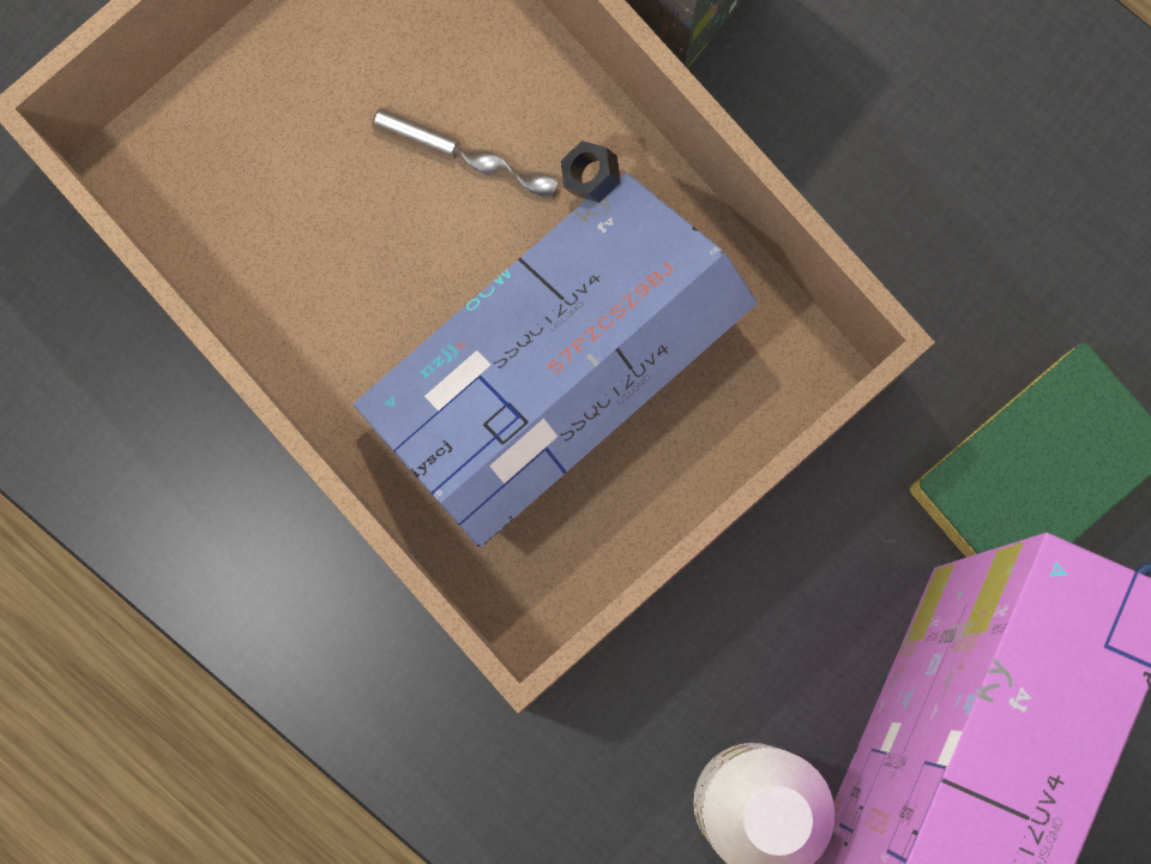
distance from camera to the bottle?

I'd estimate 1086 mm.

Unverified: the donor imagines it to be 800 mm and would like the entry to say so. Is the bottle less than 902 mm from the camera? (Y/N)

N

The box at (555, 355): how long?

It comes to about 181 mm.

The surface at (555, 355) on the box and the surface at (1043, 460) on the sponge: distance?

Approximately 251 mm.

